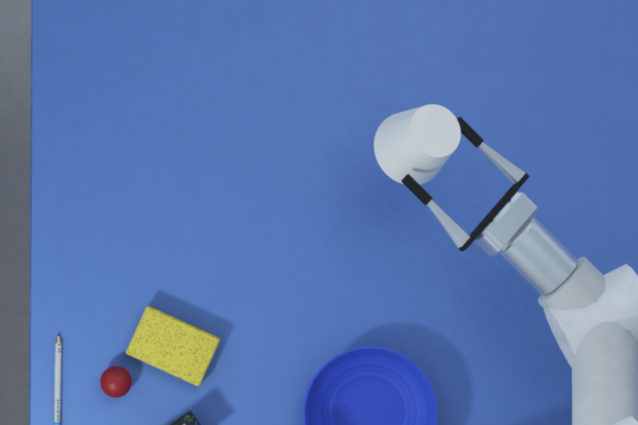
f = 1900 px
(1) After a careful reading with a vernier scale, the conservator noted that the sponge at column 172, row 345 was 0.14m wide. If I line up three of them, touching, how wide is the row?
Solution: 0.42m
